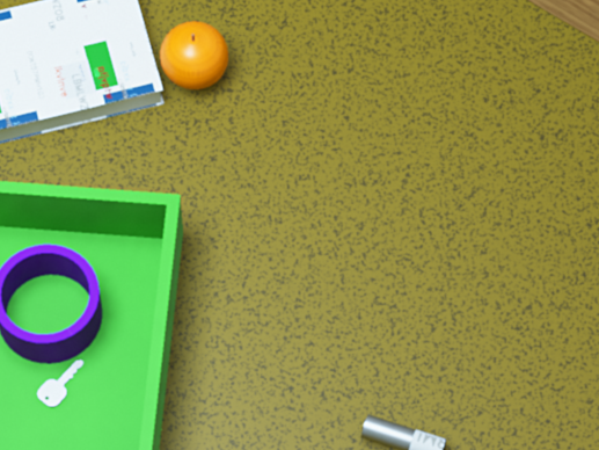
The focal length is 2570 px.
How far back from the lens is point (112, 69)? 2.32 m
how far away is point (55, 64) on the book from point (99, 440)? 0.35 m
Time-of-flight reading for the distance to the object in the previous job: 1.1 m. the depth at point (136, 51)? 2.32 m
